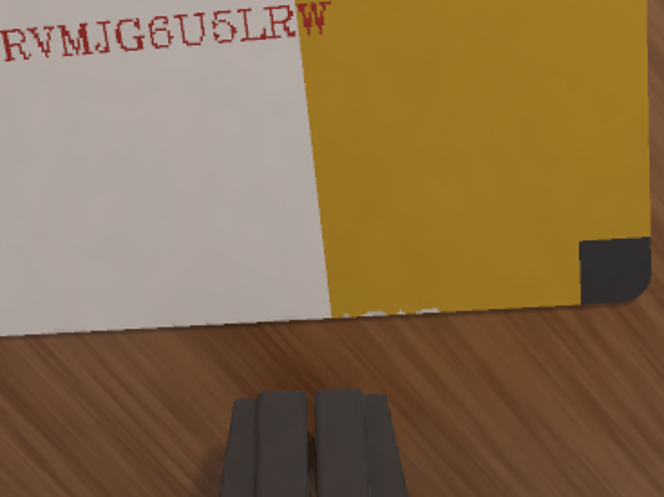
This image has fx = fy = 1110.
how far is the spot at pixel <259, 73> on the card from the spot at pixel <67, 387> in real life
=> Just about 4.7 cm.
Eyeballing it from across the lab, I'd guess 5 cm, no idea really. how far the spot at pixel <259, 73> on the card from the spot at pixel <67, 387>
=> It's about 4.7 cm.
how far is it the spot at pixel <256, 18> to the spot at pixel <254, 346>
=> About 3.9 cm apart.
